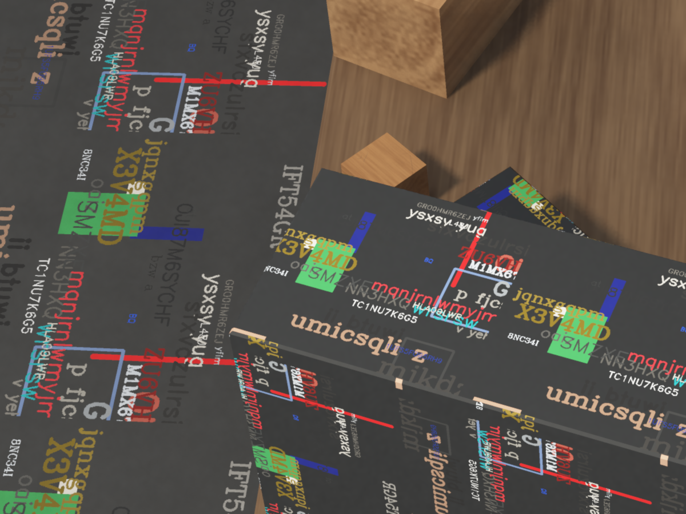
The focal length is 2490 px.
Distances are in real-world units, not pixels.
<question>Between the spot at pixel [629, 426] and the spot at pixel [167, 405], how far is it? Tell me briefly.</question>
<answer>Roughly 134.6 centimetres.</answer>
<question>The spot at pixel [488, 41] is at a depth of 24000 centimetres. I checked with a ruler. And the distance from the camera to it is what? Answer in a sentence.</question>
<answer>Roughly 105.4 centimetres. The 24000 centimetres figure must have the wrong number or unit.</answer>
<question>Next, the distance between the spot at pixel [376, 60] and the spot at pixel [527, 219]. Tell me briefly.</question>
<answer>roughly 13.5 centimetres</answer>
